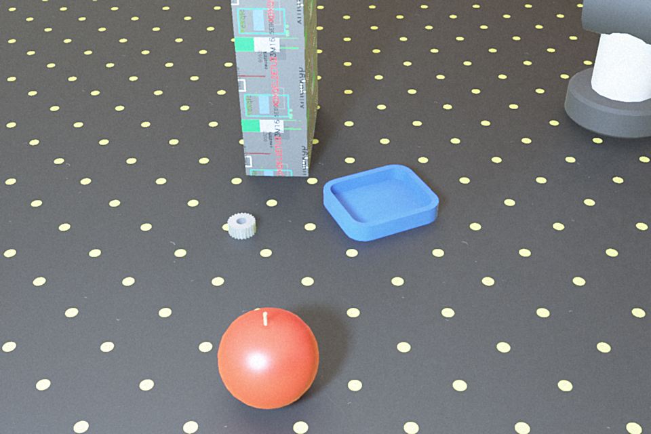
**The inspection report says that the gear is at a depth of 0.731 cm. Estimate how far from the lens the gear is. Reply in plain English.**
It looks closer to 0.731 m, so I'd double-check that 0.731 cm.

